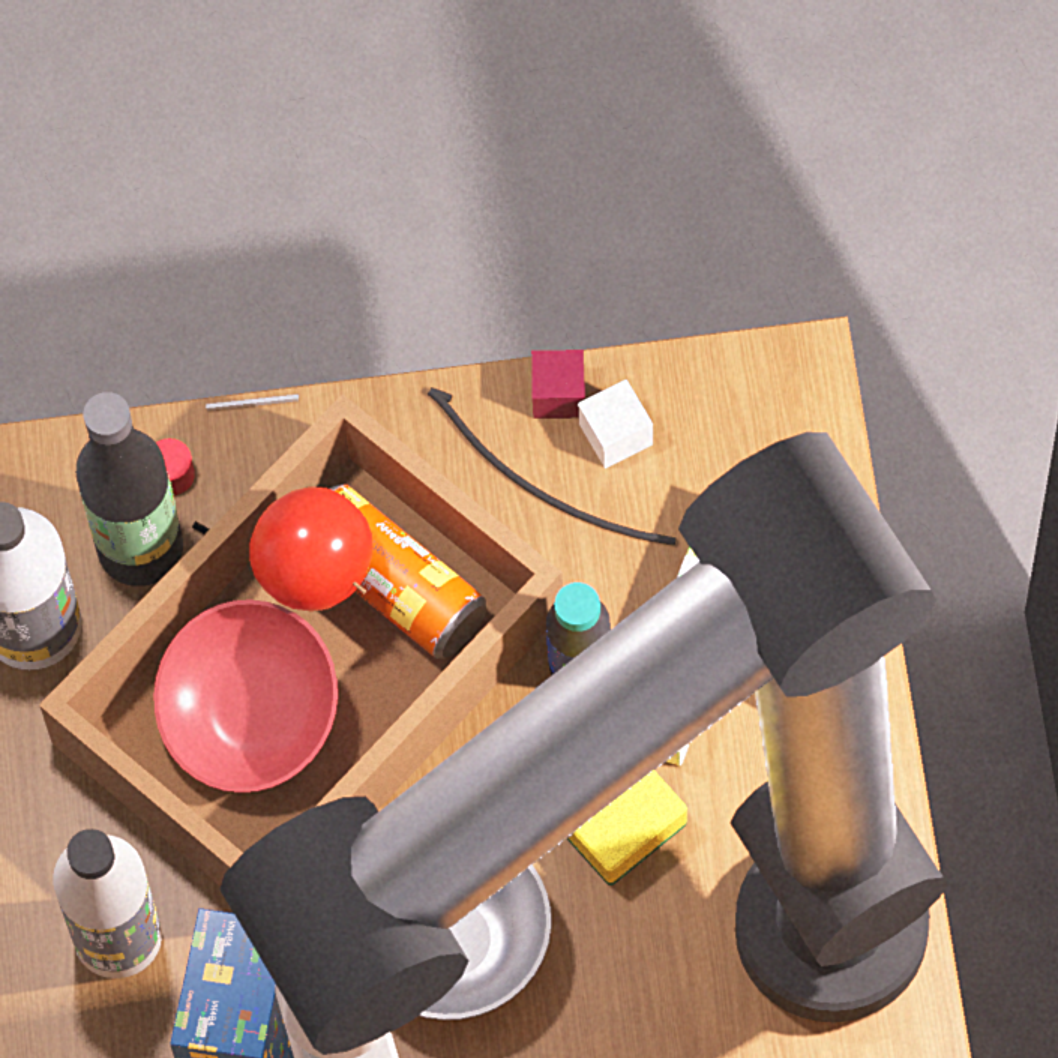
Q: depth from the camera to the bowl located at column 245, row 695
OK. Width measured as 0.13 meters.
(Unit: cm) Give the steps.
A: Actual size = 13.0 cm (your figure)
Edges: (155, 696), (336, 696)
Apparent size = 336 - 155 = 181 px
Focal length ≈ 5230 px
Distance from the camera = focal length · actual size / apparent size = 5230 · 13.0 / 181 = 375.6 cm
